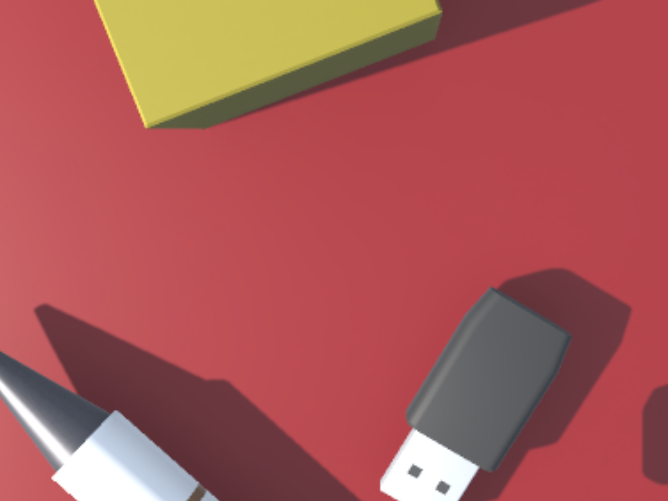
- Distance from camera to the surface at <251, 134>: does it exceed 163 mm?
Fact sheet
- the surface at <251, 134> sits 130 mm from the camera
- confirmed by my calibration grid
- no
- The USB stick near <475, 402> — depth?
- 126 mm.
